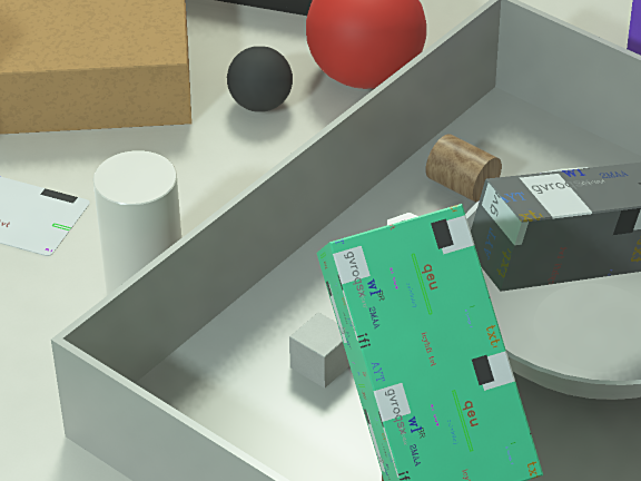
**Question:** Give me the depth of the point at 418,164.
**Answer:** 1.204 m

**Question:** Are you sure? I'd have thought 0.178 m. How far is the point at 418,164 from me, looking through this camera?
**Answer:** 1.204 m

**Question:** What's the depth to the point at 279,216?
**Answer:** 1.113 m

